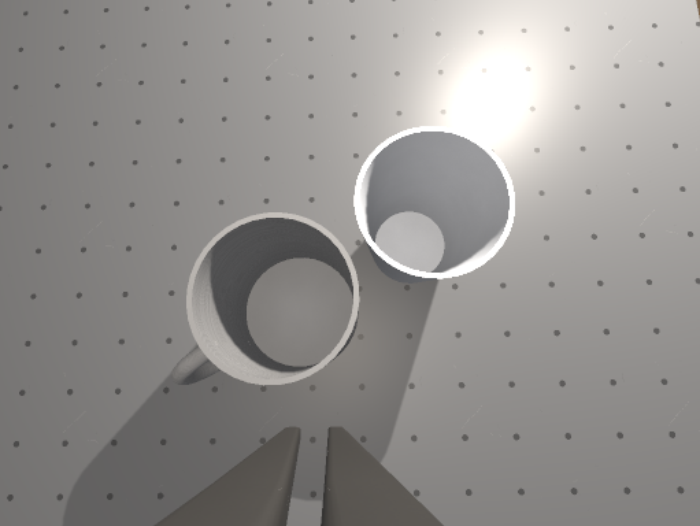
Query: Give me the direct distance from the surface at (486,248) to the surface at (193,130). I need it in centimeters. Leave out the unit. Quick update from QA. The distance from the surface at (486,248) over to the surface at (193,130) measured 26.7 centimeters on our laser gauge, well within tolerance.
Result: 26.7
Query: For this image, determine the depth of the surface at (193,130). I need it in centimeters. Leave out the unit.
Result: 33.8
